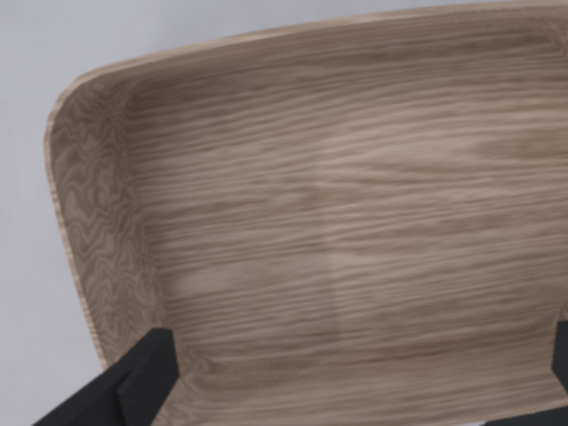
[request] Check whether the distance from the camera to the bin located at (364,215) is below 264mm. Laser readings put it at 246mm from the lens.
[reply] yes
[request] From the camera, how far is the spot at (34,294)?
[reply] 285mm
